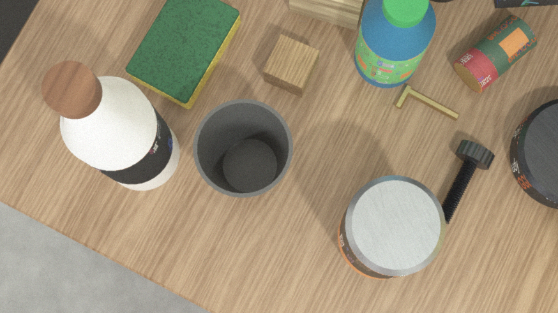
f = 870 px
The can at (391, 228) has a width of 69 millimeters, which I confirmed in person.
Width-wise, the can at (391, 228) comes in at 69 millimeters.
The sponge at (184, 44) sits 692 millimeters from the camera.
